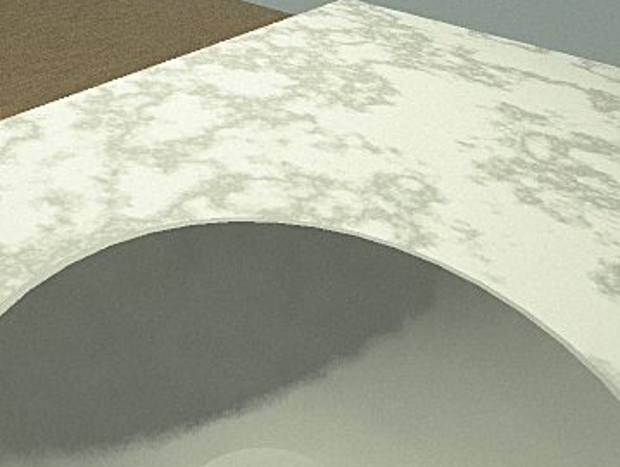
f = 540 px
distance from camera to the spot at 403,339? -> Measured from the camera, the spot at 403,339 is 203 mm away.
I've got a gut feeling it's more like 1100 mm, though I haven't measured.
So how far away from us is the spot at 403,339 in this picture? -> The camera sees the spot at 403,339 at a depth of 203 mm.
